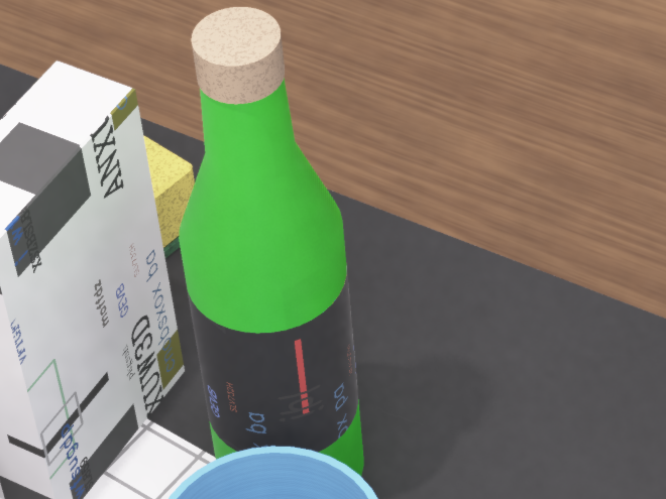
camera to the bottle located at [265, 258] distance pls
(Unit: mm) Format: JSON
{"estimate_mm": 794}
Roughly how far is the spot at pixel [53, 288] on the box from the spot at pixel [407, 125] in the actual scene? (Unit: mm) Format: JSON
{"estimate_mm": 1214}
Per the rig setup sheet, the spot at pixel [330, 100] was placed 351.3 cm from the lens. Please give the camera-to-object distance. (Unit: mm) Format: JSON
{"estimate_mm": 3513}
